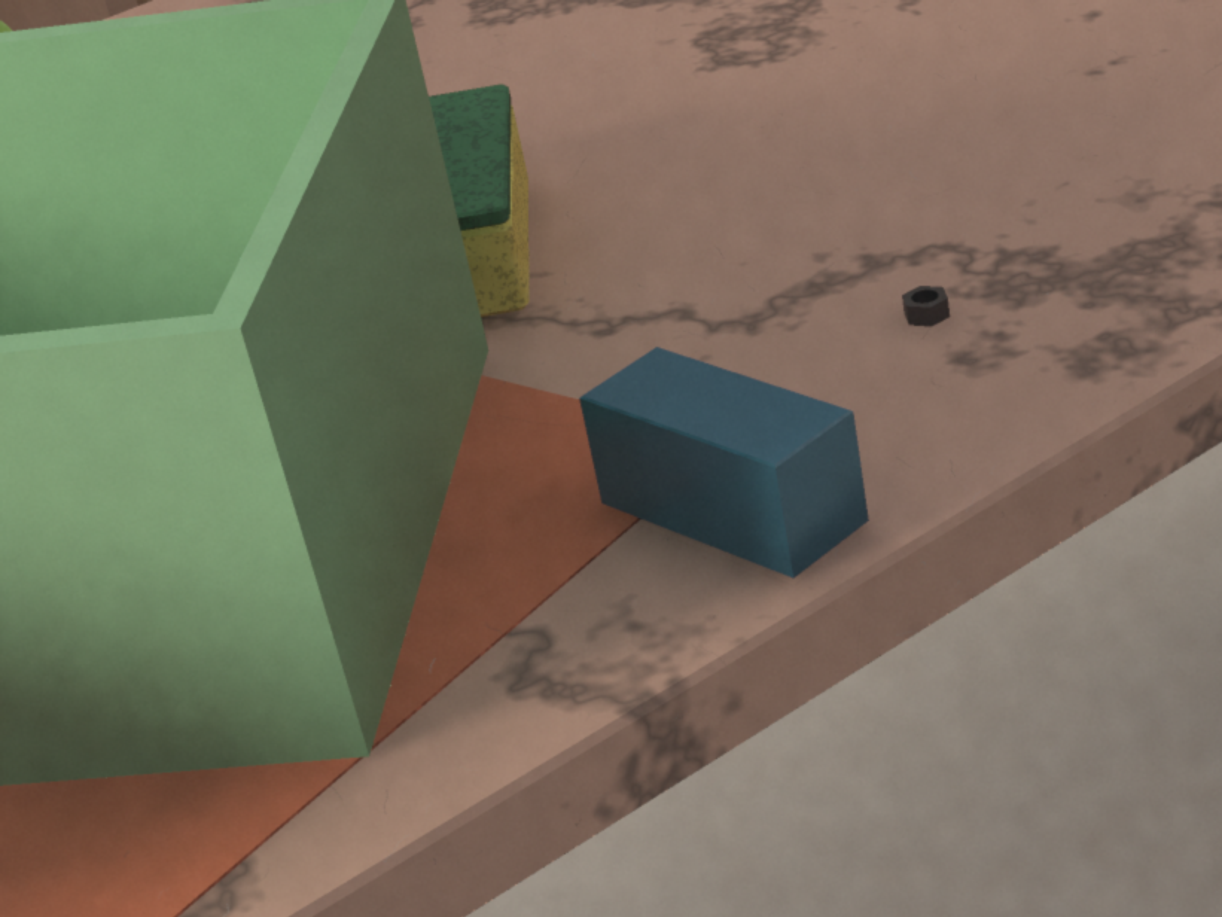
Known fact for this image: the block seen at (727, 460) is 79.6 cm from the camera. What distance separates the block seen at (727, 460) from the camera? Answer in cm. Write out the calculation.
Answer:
Depth = 79.6 cm (your figure)
Answer: 79.6 cm
